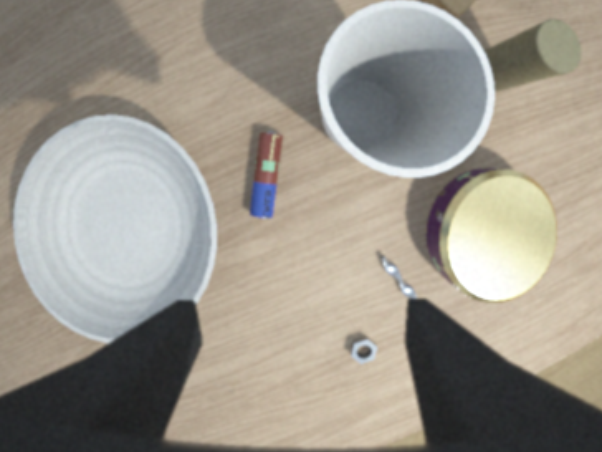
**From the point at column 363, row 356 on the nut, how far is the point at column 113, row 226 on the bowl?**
18.7 cm

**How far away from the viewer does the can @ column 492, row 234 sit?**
23.6 cm

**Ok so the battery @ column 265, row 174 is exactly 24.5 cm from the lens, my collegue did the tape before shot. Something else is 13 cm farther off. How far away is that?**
37.5 cm

